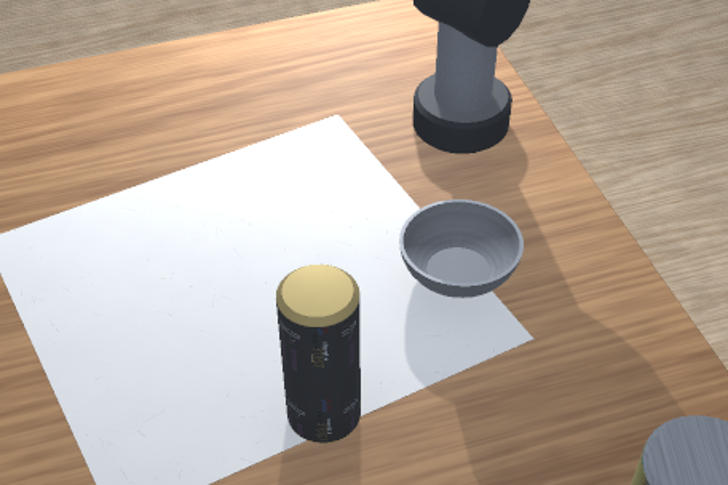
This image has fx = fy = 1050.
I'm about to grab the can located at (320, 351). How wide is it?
roughly 5.1 centimetres
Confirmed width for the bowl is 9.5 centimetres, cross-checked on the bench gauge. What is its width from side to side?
According to the information above, 9.5 centimetres.
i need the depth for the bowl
The depth is 85.5 centimetres.
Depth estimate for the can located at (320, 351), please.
It's 65.8 centimetres away.
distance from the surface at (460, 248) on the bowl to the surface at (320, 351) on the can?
I get 24.3 centimetres.
